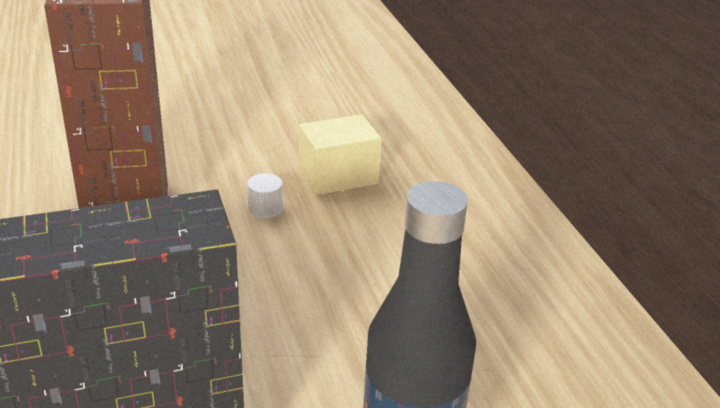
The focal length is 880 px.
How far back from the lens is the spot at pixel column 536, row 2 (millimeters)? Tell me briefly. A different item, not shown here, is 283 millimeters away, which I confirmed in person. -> It's 3078 millimeters away.
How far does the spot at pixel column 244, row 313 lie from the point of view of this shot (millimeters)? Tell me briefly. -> Looks like 701 millimeters.
